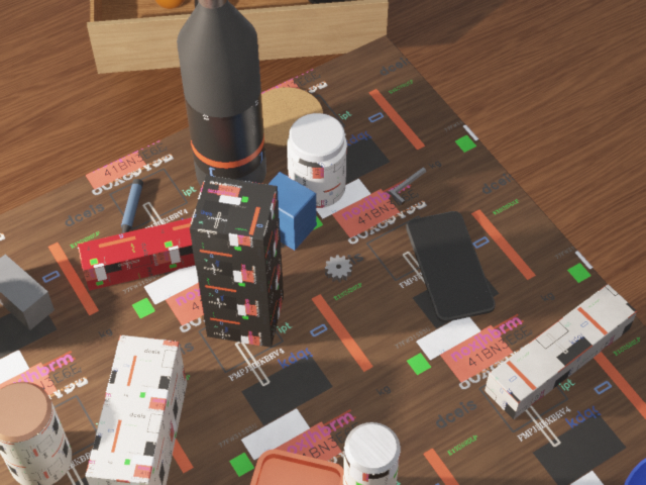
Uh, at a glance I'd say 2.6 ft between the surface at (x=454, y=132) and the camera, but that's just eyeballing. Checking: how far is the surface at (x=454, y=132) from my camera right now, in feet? 5.1 ft
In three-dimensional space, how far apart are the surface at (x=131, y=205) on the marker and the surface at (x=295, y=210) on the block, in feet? 0.7 ft
